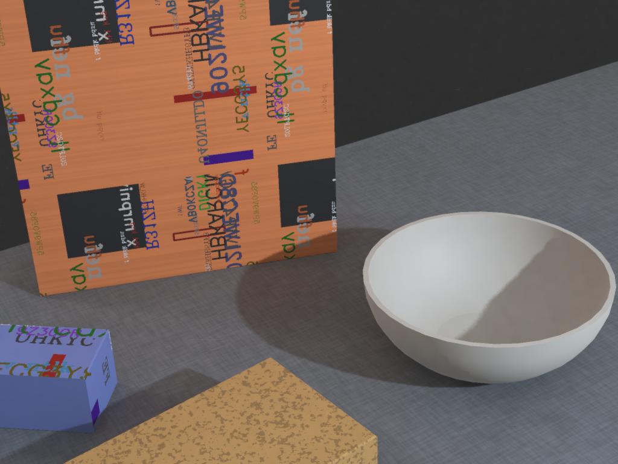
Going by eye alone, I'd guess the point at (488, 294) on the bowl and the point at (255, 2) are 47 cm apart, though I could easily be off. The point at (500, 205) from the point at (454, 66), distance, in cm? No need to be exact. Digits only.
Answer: 204
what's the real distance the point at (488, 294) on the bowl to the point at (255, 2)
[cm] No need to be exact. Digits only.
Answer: 22
